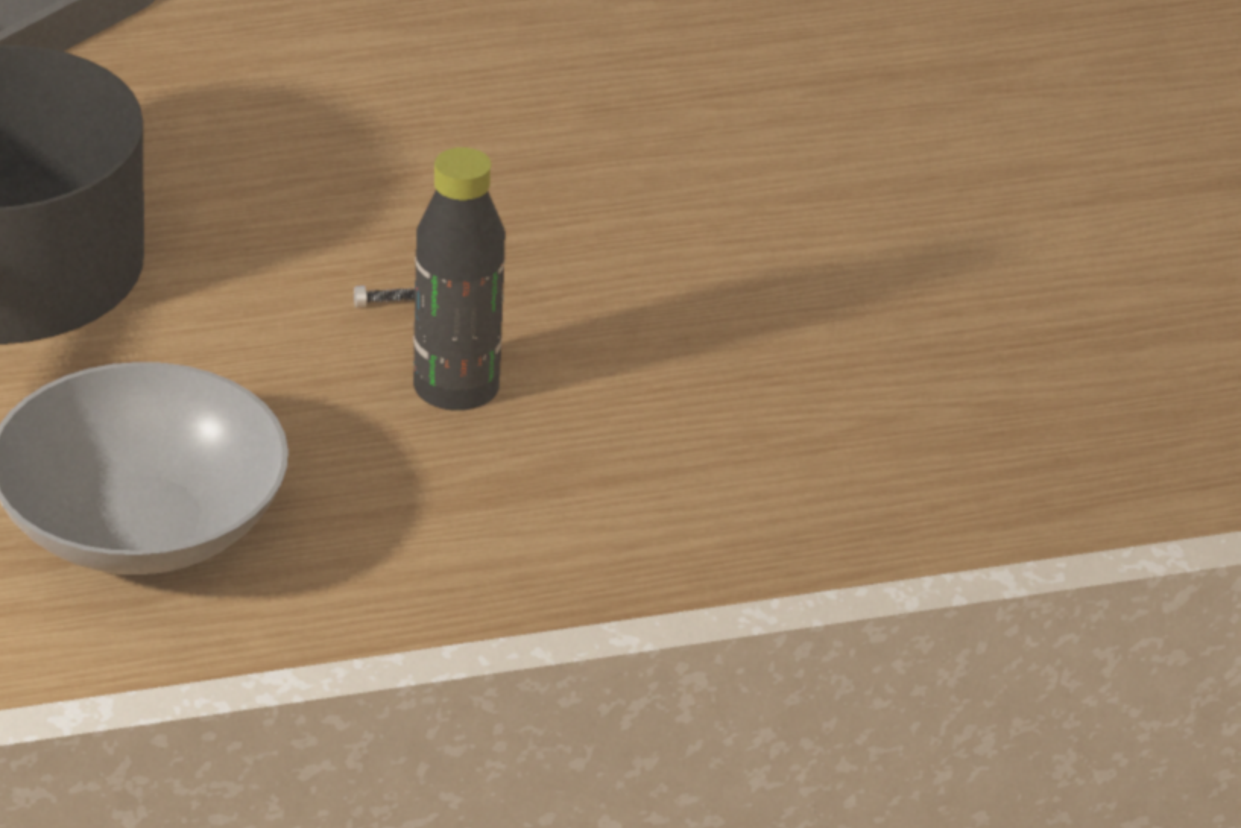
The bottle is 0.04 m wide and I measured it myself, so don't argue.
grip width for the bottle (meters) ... 0.04
